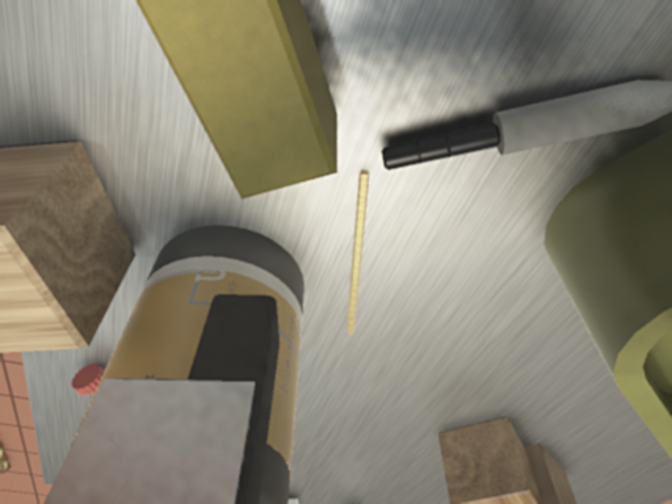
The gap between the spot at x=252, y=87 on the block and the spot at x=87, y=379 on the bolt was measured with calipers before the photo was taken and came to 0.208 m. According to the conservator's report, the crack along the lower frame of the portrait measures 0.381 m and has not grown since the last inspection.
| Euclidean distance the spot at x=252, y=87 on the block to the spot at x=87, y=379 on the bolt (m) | 0.208 |
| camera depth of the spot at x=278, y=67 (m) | 0.108 |
